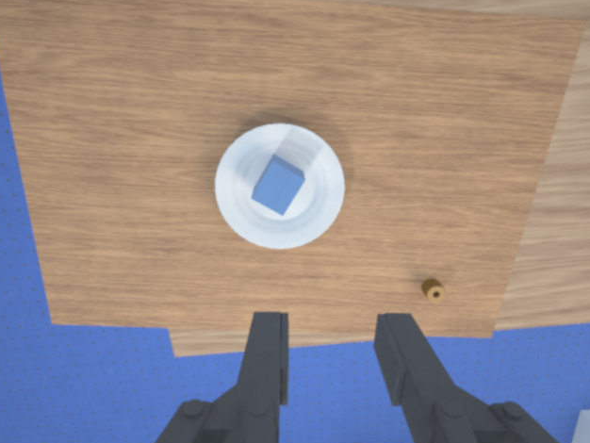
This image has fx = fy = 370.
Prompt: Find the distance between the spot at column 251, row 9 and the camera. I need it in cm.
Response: 35.9 centimeters

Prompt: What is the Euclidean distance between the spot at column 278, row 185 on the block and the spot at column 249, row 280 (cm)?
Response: 14.7 centimeters

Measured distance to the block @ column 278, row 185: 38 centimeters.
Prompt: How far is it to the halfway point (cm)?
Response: 19 centimeters

